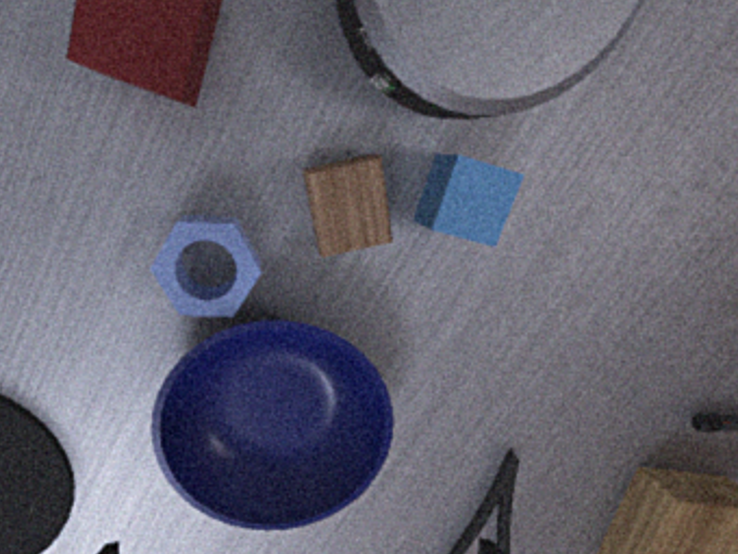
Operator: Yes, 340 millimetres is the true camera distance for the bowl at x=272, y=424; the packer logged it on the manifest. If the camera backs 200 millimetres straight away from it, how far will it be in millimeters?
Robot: 540 millimetres
